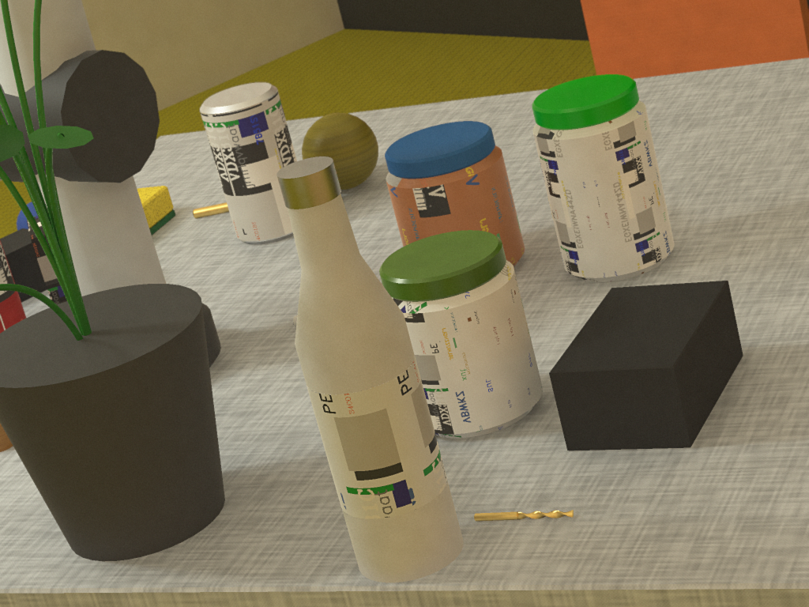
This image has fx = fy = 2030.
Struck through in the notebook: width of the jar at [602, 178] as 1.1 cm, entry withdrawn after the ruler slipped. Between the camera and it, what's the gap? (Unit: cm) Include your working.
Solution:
Real span ≈ 7.9 cm
Edges: (546, 191), (658, 166)
Span in the image = √((658 - 546)² + (191 - 166)²) = 115 px
Depth = focal length × real span / span in the image = 2030 × 7.9 / 115 = 139.5 cm
